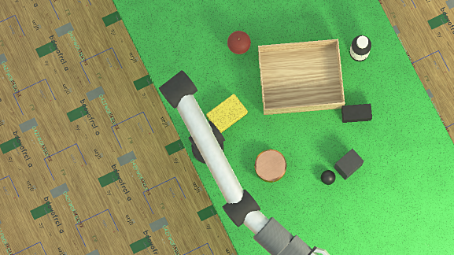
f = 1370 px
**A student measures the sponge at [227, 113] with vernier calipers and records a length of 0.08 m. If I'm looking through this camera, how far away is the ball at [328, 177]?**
3.19 m

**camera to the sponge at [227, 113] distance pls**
3.22 m

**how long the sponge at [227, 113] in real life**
0.08 m

